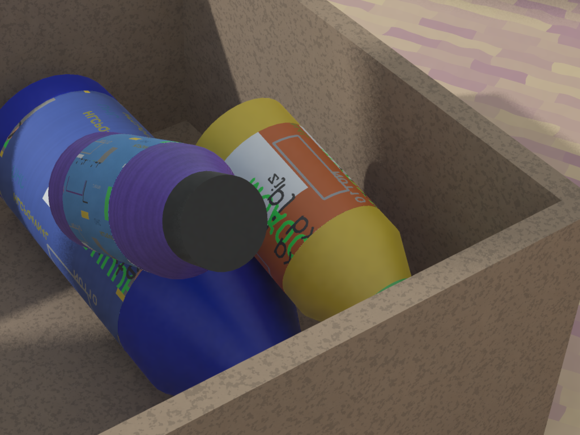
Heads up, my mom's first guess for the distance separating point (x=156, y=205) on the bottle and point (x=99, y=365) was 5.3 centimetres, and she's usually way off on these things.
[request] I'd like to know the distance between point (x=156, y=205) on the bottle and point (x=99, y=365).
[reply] 14 centimetres
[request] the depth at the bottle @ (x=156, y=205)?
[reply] 37.3 centimetres
